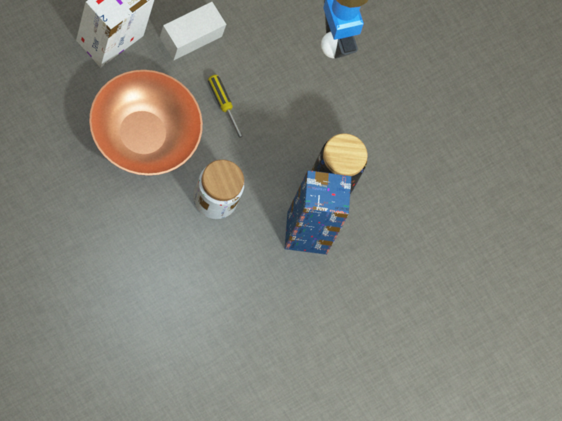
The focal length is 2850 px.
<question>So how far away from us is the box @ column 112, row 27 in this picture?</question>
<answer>approx. 15.2 ft</answer>
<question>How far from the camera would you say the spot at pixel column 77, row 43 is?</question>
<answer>approx. 15.8 ft</answer>
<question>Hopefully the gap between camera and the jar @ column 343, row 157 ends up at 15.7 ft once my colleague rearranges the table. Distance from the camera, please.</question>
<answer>approx. 15.3 ft</answer>
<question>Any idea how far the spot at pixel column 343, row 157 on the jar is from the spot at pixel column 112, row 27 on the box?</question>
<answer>approx. 1.4 ft</answer>
